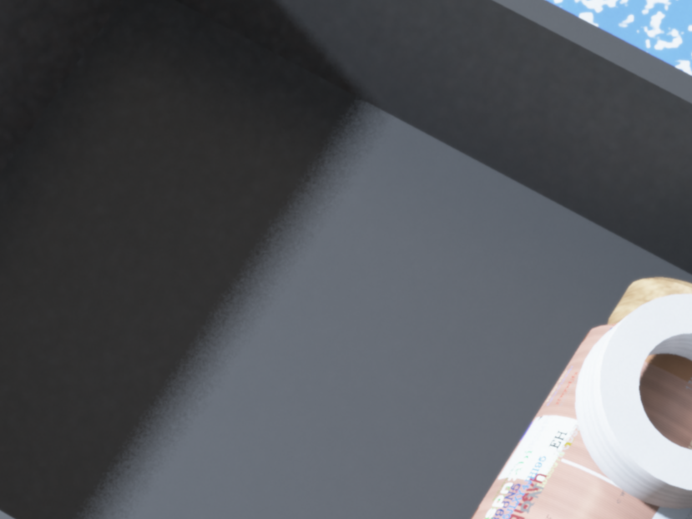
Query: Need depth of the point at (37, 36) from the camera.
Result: 1094 mm.
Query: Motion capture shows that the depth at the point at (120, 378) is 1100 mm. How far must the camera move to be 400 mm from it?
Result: 700 mm.
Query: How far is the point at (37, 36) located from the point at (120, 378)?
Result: 103 mm.
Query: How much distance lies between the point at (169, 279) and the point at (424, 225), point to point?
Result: 77 mm.
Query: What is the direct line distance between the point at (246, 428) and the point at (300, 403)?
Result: 17 mm.
